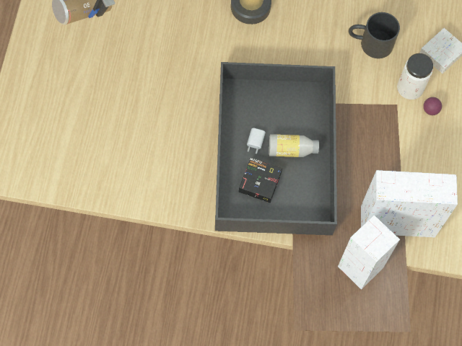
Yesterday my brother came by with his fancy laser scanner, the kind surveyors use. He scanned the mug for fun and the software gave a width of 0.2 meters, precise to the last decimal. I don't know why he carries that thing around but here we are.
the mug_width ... 0.2 meters.
